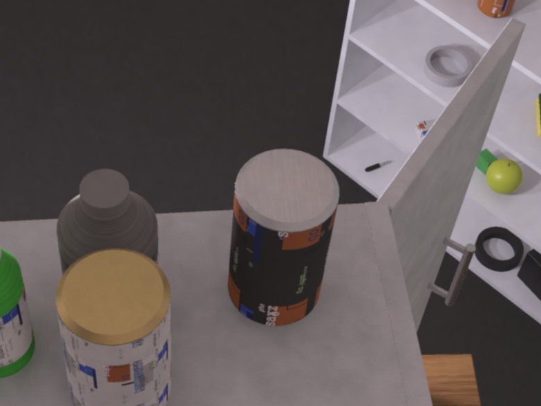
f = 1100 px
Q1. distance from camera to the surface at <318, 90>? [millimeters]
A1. 2737 mm

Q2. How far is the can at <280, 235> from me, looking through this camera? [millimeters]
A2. 676 mm

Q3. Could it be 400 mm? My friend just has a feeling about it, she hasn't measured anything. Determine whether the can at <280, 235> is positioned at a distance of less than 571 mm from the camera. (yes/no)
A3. no

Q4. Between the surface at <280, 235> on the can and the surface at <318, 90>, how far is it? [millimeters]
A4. 2086 mm

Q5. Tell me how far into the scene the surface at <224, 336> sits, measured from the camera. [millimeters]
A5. 760 mm

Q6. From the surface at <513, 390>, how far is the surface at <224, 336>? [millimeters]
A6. 1626 mm

